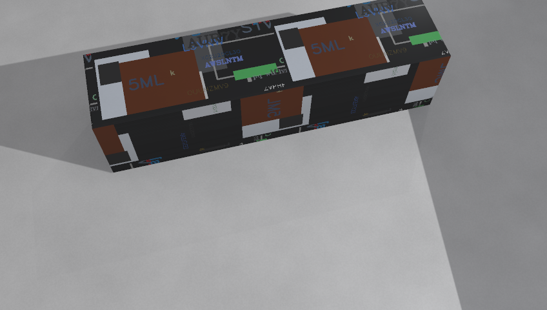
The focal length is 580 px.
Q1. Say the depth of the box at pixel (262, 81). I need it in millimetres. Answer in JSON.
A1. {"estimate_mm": 273}

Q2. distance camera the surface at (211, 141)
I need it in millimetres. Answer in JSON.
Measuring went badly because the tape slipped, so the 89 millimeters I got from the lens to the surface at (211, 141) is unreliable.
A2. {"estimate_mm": 294}

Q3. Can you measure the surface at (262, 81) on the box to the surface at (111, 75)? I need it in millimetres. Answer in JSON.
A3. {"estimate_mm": 72}

